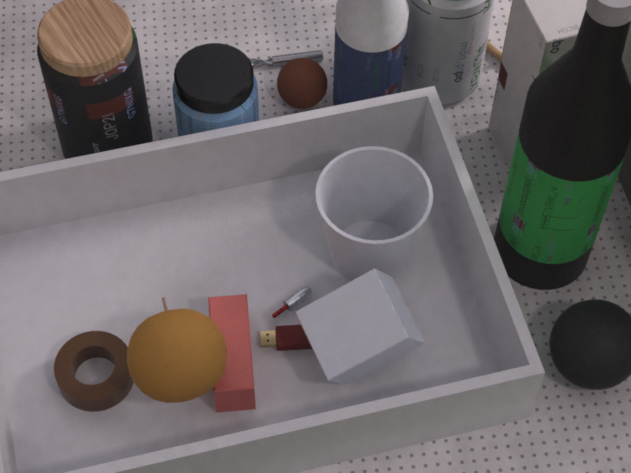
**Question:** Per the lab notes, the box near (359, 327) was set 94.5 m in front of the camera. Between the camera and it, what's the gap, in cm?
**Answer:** I think there's been a mix-up: it looks like 94.5 centimetres, not 94.5 m.

